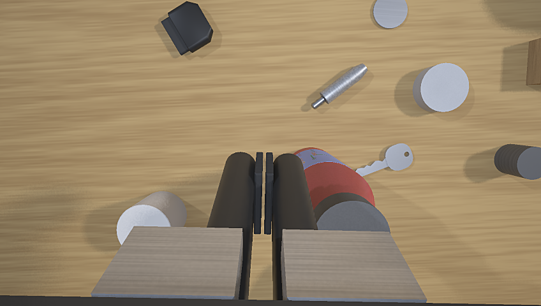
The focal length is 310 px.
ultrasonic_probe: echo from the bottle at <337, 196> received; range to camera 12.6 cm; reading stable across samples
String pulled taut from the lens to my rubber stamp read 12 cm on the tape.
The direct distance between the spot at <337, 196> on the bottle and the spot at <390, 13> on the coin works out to 17.3 cm.
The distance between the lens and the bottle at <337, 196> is 12.6 cm.
